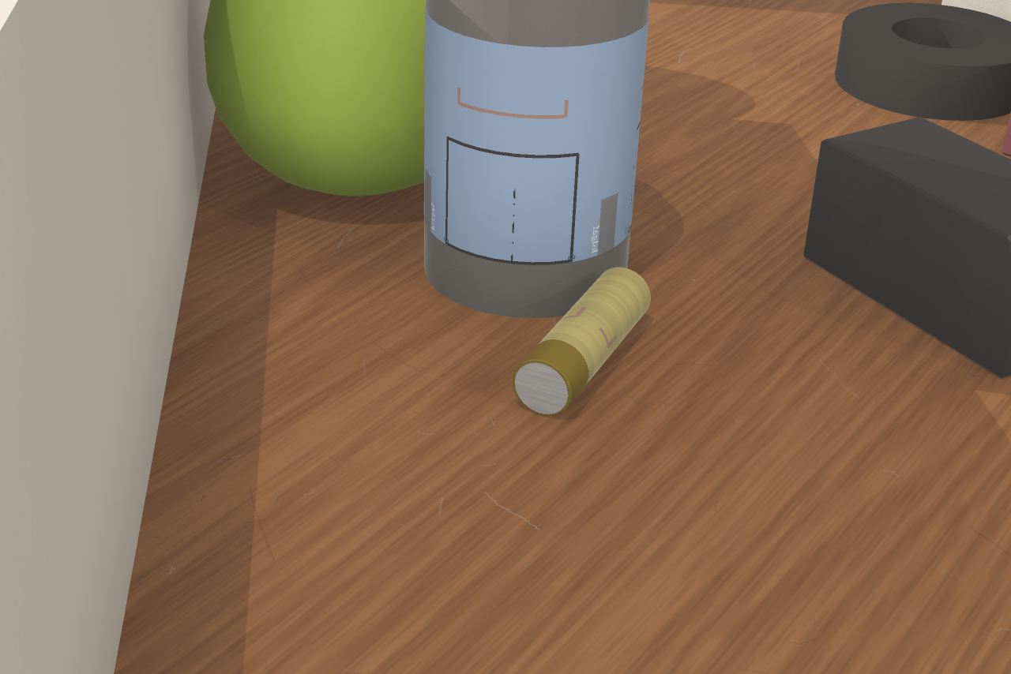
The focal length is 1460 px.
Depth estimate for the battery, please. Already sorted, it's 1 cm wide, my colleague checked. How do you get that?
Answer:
True size = 1.0 cm (your figure)
Edges: (560, 320), (604, 361)
Size in the image = √((604 − 560)² + (361 − 320)²) = 60 px
Distance = focal length × true size ÷ size in the image = 1460 × 1.0 ÷ 60 = 24.3 cm
